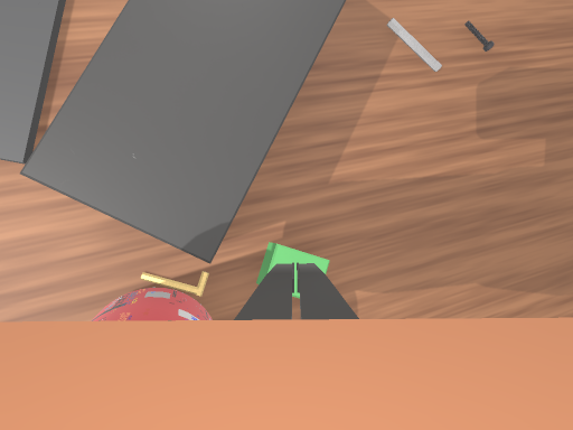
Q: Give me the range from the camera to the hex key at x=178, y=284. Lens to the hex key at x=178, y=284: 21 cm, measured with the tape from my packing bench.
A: 21 cm
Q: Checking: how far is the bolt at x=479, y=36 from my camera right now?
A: 27.3 cm
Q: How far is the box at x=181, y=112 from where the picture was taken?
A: 12.8 cm
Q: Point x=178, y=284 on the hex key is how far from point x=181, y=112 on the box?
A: 11.6 cm
